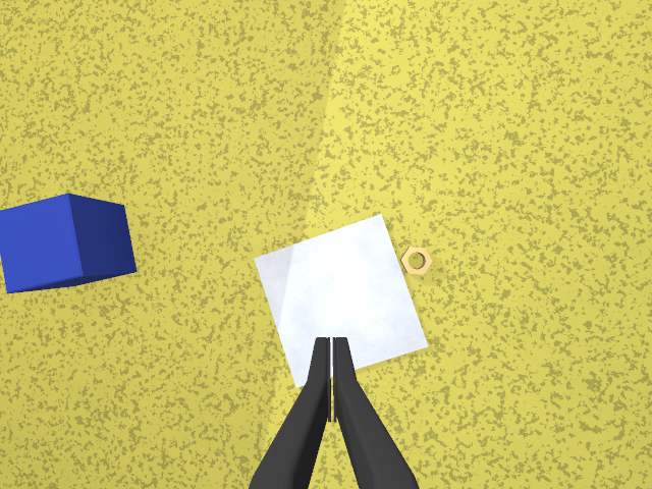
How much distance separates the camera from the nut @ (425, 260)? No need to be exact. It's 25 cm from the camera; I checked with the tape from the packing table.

25 cm.

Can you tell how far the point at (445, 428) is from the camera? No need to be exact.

About 25 cm.

